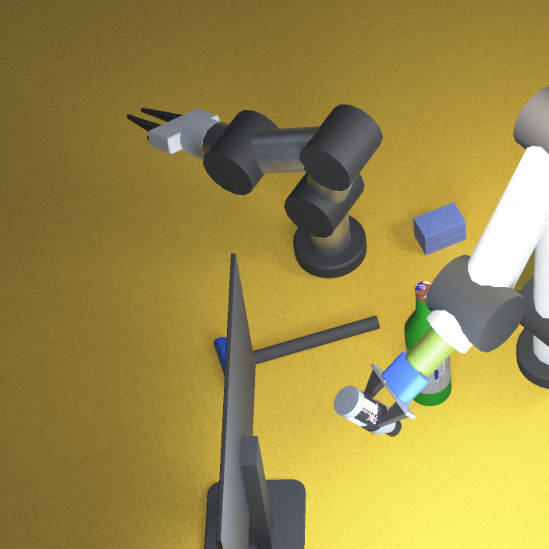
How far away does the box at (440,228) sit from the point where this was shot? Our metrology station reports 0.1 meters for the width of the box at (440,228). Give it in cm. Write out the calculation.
Actual size ~ 10.0 cm (as stated)
Edges: (416, 238), (463, 219)
Size in pixels = sqrt((463 - 416)**2 + (238 - 219)**2) = 51 px
Focal length ~ 2250 px
Distance = focal length * actual size / size in pixels = 2250 * 10.0 / 51 = 441.2 cm
